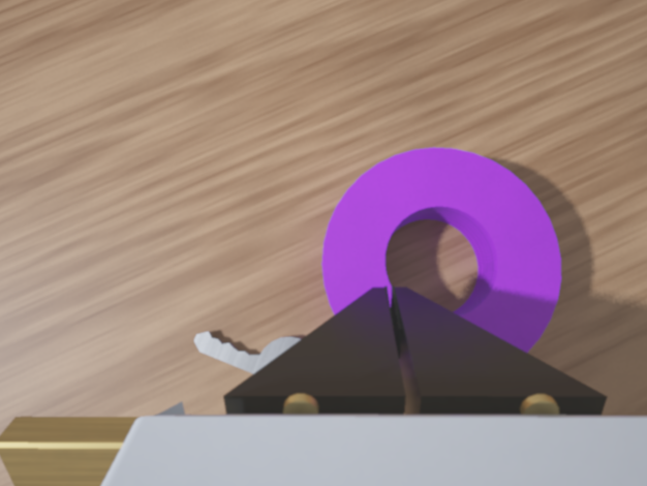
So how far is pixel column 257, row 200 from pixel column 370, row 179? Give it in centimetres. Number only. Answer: 4.1
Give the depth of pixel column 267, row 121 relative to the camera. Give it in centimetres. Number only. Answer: 15.5
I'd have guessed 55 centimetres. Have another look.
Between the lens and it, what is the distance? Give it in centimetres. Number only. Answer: 15.5
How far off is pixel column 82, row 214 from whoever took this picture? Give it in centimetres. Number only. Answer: 15.3
